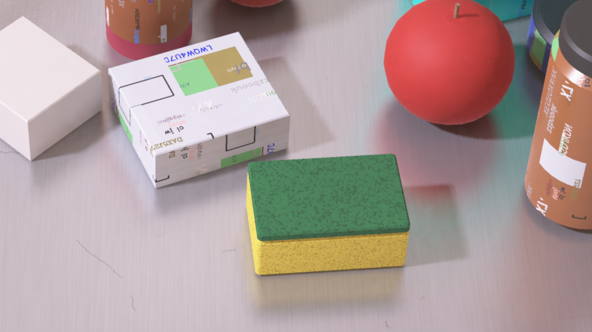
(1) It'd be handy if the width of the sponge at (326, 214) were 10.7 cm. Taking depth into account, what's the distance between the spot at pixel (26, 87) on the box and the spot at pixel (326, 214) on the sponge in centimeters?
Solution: 19.8
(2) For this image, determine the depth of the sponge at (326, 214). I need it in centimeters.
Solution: 103.8
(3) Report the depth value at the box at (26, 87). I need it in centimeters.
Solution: 110.2
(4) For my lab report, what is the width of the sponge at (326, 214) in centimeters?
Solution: 8.8
